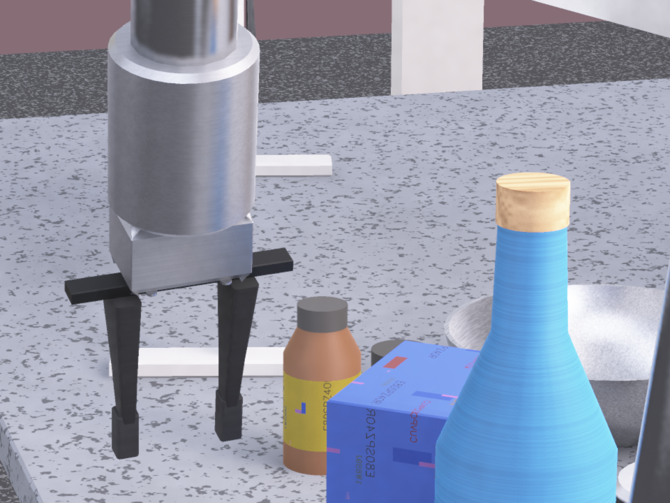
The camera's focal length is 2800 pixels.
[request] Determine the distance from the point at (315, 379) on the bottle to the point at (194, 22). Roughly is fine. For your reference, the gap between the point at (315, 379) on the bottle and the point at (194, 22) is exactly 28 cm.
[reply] 28 cm.
